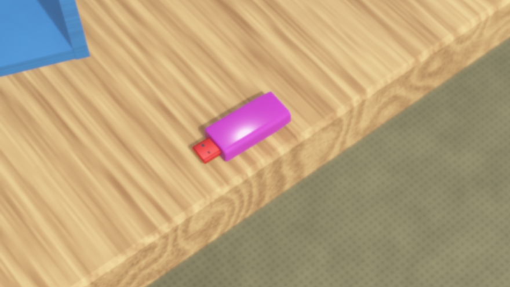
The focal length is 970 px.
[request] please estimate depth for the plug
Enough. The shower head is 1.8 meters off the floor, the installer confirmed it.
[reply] 0.339 meters.
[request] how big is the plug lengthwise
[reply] My estimate is 0.036 meters.
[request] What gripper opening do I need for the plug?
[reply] 0.014 meters, roughly.
